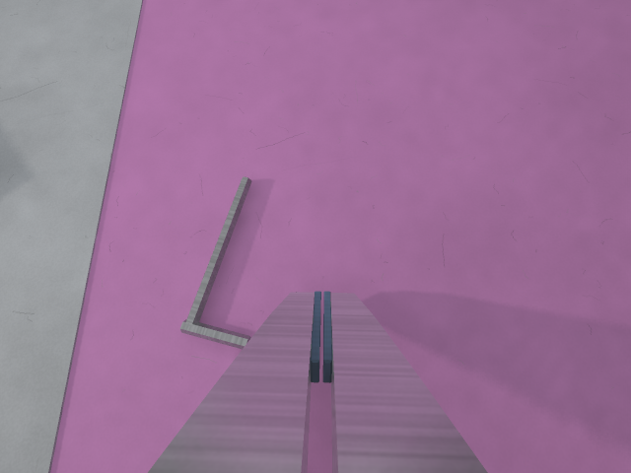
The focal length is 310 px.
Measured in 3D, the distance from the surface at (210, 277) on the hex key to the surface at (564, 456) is 12.7cm.
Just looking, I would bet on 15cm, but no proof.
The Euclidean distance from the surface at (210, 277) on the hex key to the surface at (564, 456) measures 12.7cm.
